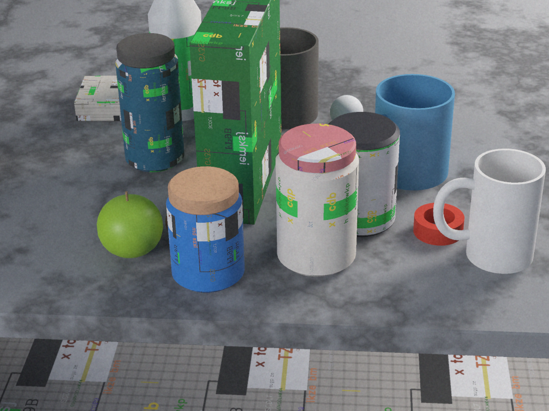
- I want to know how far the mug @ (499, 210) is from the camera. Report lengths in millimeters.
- The camera is 1024 mm from the mug @ (499, 210).
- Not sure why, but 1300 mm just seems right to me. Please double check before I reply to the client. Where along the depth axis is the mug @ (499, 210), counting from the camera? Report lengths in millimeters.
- Approximately 1024 mm.
